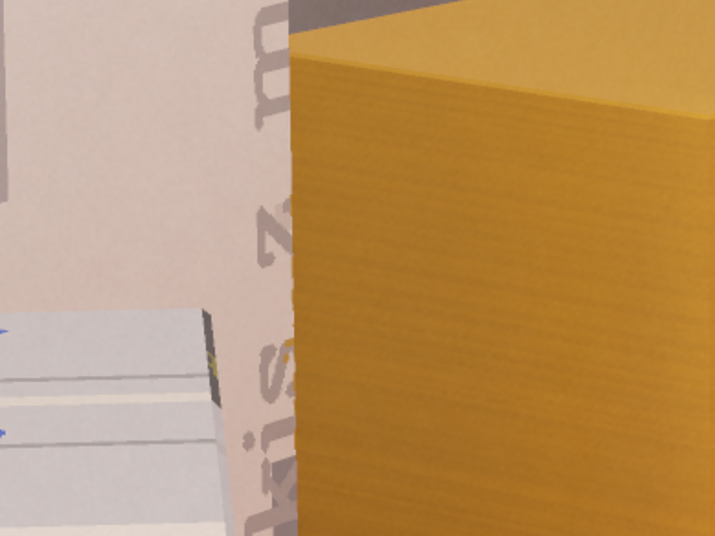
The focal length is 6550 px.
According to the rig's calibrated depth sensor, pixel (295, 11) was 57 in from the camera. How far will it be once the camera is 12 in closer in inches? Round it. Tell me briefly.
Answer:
Going by the figure you gave, it's 45 in.
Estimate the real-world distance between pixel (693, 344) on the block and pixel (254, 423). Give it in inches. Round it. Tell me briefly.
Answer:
Taking depth into account, pixel (693, 344) on the block and pixel (254, 423) are 2 in apart.
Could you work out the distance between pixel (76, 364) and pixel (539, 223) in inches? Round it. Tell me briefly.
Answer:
A string stretched from pixel (76, 364) to pixel (539, 223) would measure 6 in.
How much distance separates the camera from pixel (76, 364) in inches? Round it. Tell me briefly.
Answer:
Pixel (76, 364) is at a depth of 27 in.
